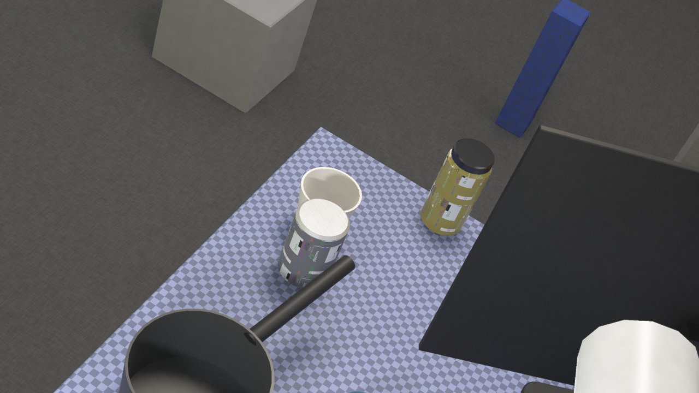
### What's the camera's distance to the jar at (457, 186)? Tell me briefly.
The jar at (457, 186) sits 154.3 cm from the camera.

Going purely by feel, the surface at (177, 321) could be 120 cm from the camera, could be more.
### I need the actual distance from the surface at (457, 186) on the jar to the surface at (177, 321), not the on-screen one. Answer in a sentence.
The Euclidean distance from the surface at (457, 186) on the jar to the surface at (177, 321) measures 47.6 cm.

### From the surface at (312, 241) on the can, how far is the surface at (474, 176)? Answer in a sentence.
As the crow flies, the surface at (312, 241) on the can to the surface at (474, 176) is 27.5 cm.

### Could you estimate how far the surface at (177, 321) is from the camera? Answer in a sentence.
The range from the camera to the surface at (177, 321) is 127.5 cm.

